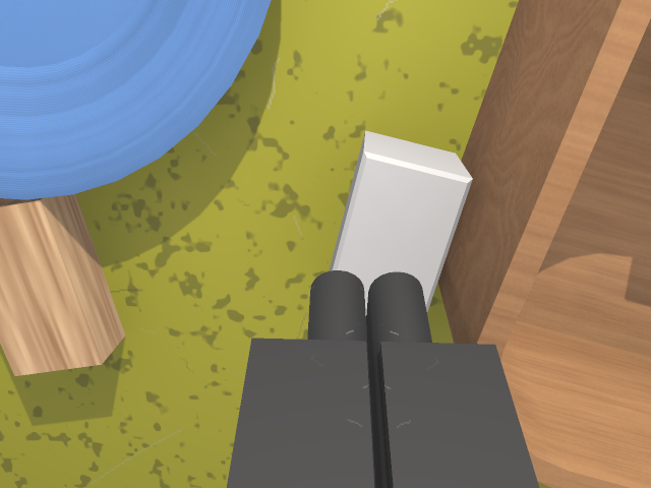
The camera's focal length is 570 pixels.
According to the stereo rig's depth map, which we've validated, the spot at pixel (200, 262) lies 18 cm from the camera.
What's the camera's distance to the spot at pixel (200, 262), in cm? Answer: 18
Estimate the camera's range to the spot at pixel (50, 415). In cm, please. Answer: 20.6
